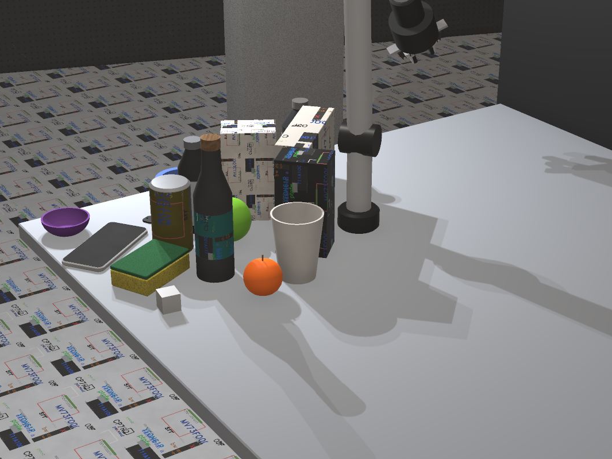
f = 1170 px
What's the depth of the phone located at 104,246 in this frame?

The depth is 6.3 ft.

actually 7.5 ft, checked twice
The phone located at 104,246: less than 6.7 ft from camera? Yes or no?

no

